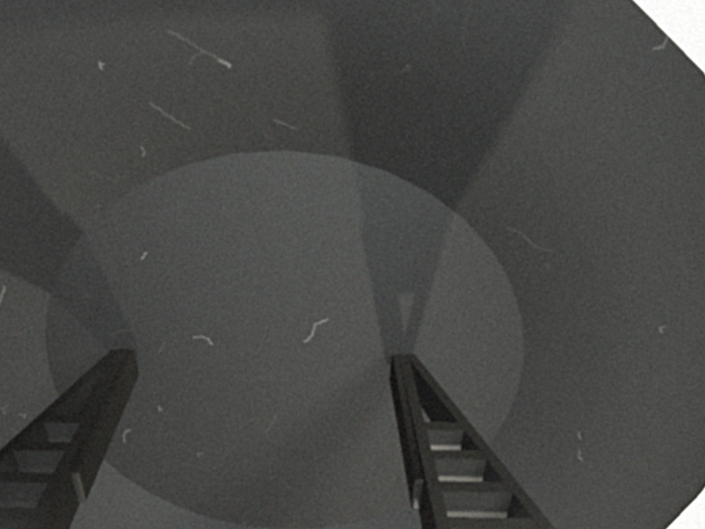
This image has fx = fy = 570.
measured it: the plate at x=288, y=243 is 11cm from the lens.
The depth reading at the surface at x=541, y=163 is 10cm.
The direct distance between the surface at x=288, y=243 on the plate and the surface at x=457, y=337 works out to 4cm.
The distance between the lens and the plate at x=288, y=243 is 11cm.
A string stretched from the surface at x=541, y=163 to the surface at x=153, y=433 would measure 10cm.
